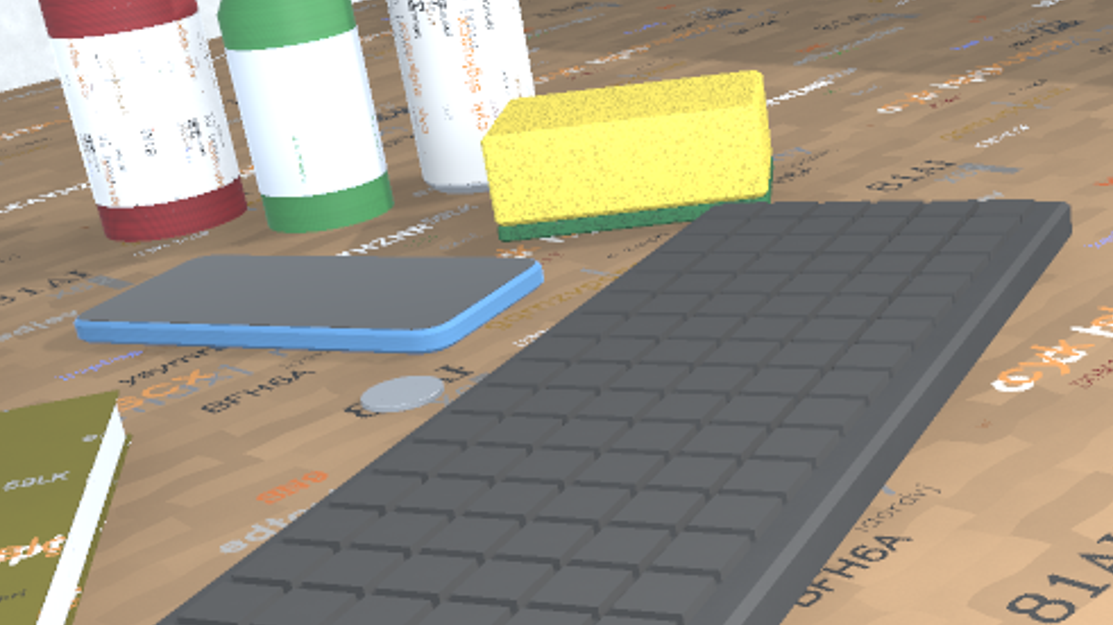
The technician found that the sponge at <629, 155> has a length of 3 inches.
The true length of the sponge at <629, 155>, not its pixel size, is 3 inches.
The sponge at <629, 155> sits 19 inches from the camera.
